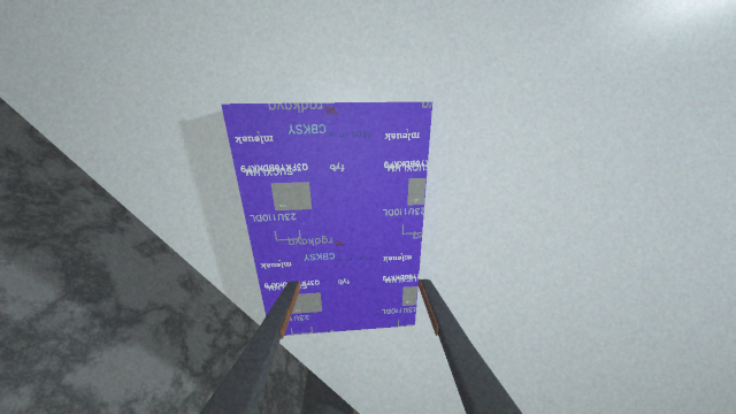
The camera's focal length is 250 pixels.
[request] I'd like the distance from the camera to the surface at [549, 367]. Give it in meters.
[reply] 0.388 m.
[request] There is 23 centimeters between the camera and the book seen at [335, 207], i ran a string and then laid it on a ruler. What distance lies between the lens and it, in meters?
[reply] 0.23 m.
